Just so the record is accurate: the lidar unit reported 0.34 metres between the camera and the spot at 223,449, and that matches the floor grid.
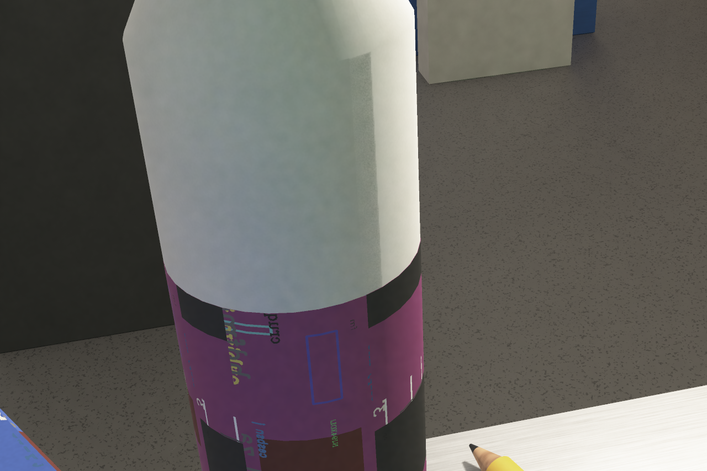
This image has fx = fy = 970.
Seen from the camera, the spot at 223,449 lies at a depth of 0.34 metres.
